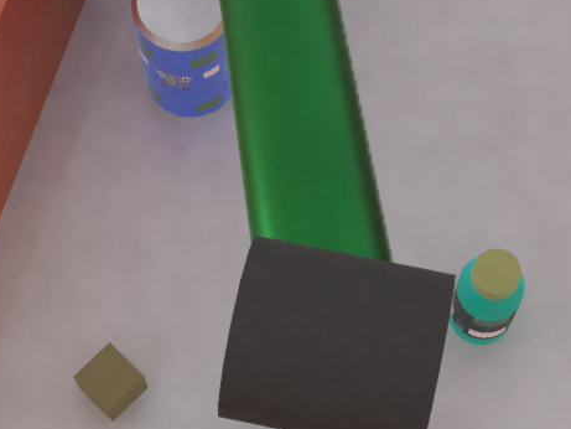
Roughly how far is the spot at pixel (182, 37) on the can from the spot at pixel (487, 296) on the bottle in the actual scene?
About 25.3 centimeters.
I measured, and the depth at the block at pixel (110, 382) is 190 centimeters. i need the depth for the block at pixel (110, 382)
190 centimeters.
